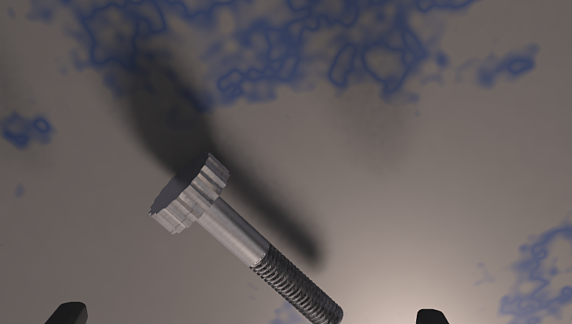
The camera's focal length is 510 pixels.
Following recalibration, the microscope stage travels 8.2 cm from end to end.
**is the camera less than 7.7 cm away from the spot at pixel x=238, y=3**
No

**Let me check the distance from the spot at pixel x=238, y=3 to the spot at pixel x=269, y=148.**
3.4 cm

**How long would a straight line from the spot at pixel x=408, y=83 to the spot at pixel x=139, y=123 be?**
6.2 cm

